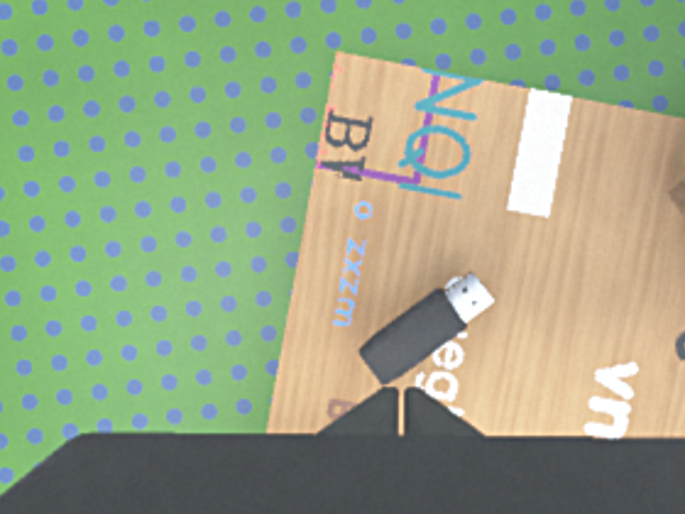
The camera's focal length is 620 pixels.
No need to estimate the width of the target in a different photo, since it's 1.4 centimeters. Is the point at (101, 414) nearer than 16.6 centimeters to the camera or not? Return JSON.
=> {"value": false}
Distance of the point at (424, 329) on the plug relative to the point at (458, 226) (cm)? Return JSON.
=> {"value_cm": 3.7}
